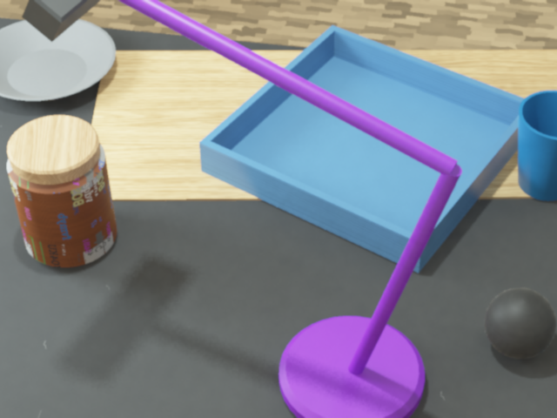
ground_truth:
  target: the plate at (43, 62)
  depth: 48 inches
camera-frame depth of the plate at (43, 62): 48 inches
